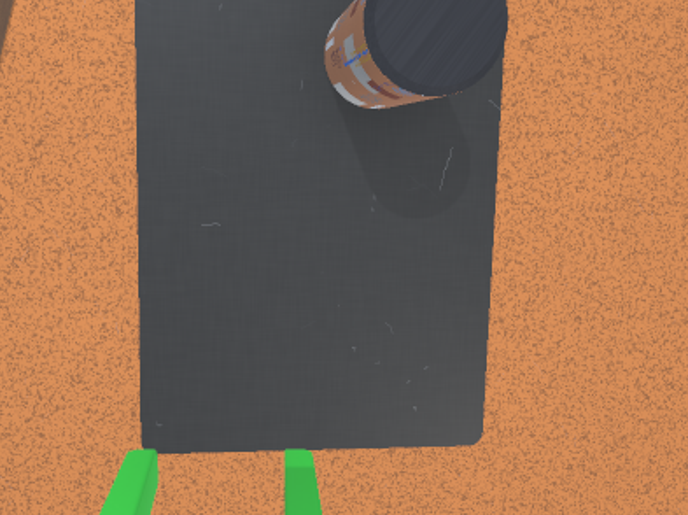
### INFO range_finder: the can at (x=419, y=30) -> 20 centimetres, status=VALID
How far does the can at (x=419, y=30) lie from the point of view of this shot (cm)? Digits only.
20

